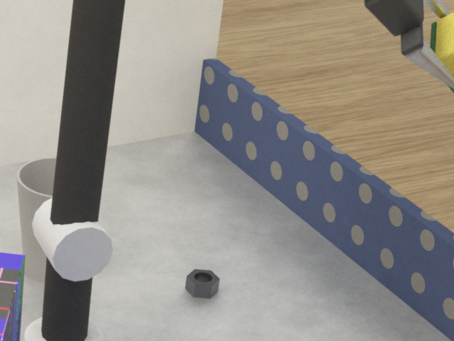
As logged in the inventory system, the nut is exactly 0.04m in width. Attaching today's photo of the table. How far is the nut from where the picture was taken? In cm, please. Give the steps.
Physical size = 4.0 cm (from the question)
Edges: (186, 282), (218, 285)
Apparent size = √((218 - 186)² + (285 - 282)²) = 32 px
Focal length ≈ 1460 px
Depth = focal length · physical size / apparent size = 1460 · 4.0 / 32 = 182.5 cm
